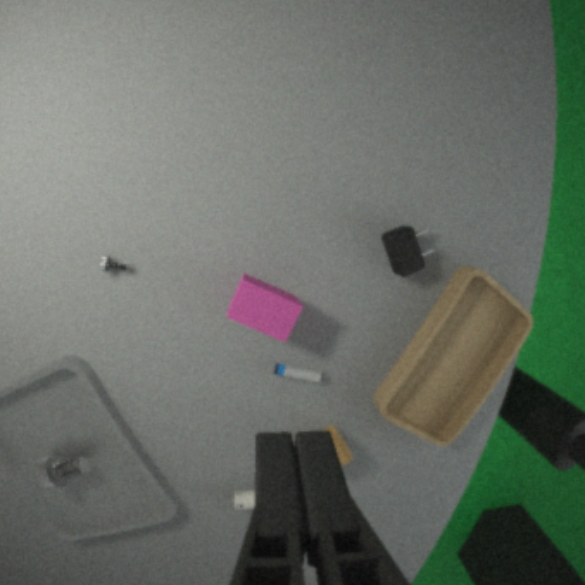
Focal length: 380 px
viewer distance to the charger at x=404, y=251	12.4 inches
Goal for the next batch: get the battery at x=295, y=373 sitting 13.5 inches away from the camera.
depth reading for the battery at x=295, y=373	13.4 inches
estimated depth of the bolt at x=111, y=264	11.9 inches
